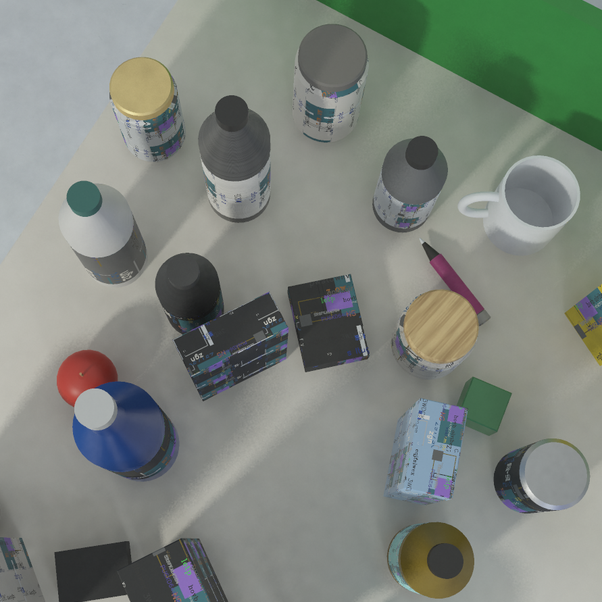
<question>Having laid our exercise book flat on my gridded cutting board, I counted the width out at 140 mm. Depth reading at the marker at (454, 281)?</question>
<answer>1095 mm.</answer>
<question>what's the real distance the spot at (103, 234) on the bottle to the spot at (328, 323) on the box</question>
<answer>258 mm.</answer>
